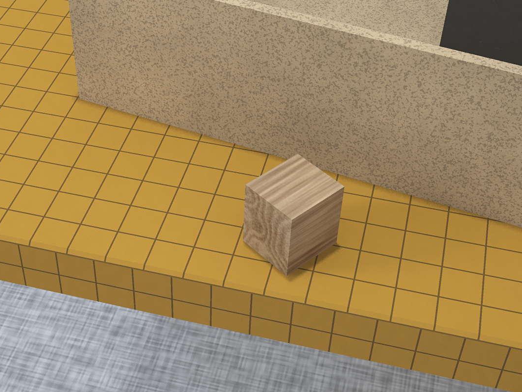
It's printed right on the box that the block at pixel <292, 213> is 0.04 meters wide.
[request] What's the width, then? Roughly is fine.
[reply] 0.04 meters
